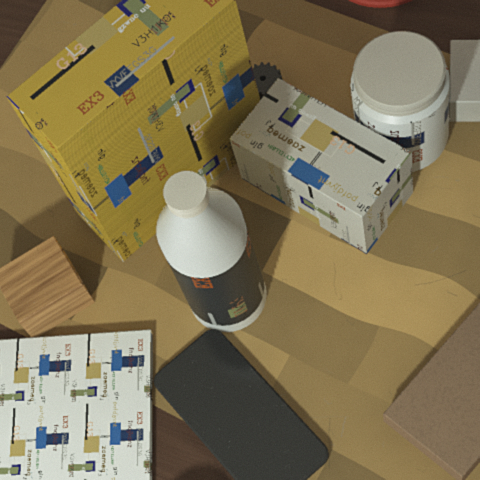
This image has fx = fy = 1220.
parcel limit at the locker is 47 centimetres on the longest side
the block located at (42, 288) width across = 6 centimetres
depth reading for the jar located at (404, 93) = 93.1 centimetres
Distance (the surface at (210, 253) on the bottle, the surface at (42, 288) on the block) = 19 centimetres
